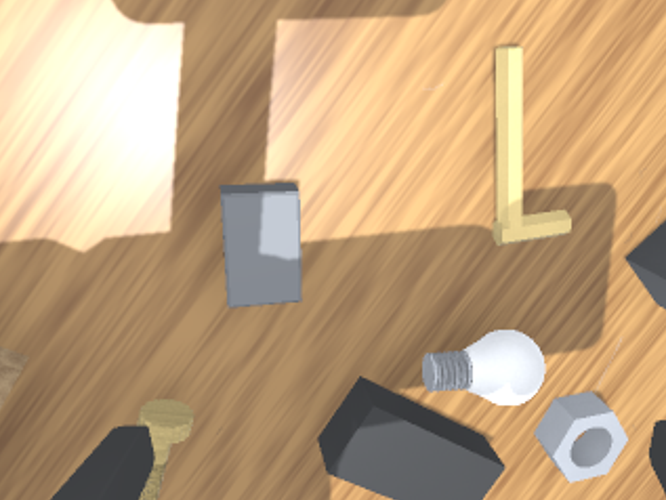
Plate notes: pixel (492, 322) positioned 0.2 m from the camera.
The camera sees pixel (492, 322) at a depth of 0.2 m.
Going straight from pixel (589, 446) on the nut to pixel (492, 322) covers 0.066 m.
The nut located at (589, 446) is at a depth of 0.218 m.
